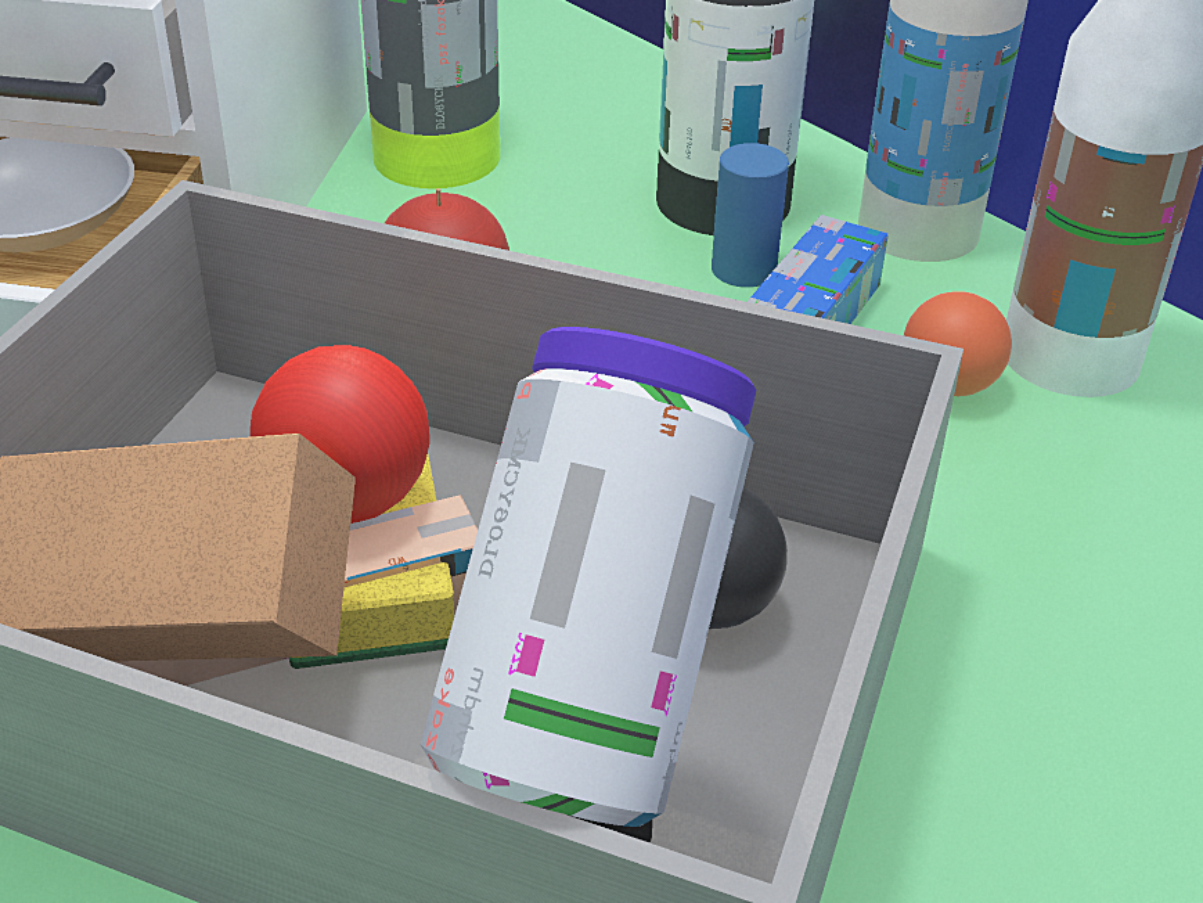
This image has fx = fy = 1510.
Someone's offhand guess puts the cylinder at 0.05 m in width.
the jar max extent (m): 0.15
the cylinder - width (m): 0.04
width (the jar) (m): 0.08
